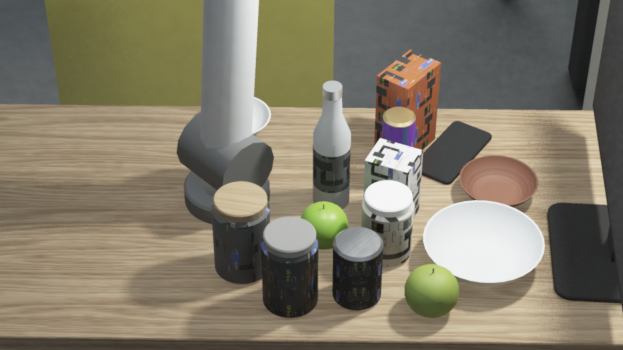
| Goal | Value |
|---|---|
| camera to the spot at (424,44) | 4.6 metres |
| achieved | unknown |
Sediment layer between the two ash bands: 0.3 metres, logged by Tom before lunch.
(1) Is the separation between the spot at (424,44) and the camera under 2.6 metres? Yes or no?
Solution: no
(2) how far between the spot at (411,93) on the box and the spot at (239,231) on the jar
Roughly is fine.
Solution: 0.4 metres
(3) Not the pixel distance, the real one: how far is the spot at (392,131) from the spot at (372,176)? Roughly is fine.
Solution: 0.1 metres
